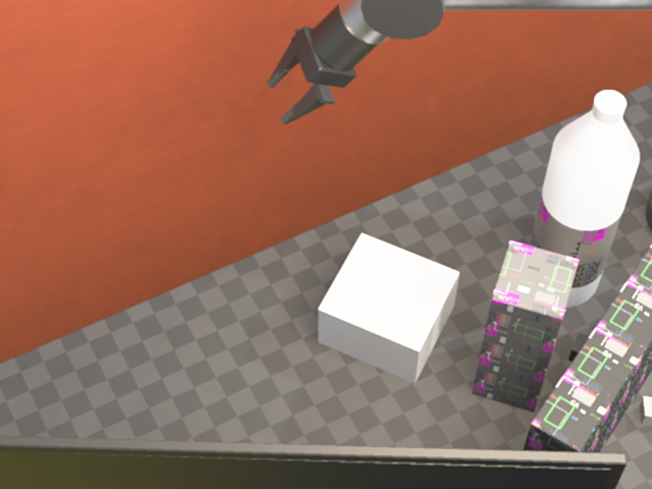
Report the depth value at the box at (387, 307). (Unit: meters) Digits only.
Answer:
1.4
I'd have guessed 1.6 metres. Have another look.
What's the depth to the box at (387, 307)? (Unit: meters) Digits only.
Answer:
1.4
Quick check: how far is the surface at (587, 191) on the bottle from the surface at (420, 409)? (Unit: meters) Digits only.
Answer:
0.3
